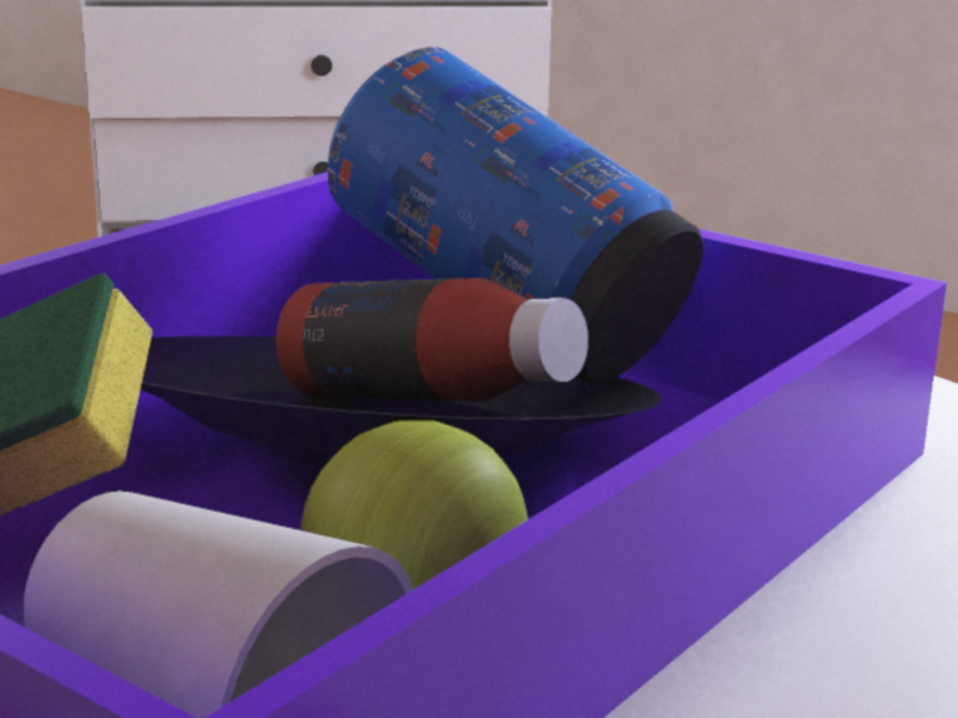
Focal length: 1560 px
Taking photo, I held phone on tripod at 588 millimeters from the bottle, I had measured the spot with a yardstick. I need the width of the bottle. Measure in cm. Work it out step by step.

Distance = 58.8 cm, as given
Edges: (432, 280), (432, 400)
Apparent size = 400 - 280 = 120 px
Real size = distance * apparent size / focal length = 58.8 * 120 / 1560 = 4.5 cm
